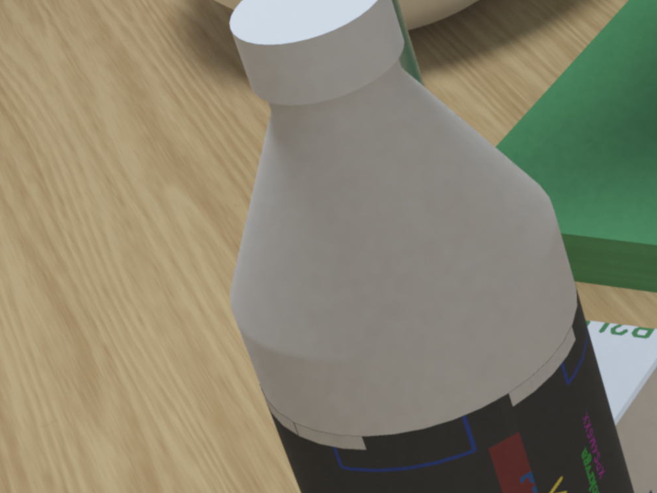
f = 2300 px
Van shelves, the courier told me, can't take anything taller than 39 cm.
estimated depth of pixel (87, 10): 92 cm.
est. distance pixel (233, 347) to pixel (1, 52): 27 cm.
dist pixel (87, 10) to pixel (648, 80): 29 cm.
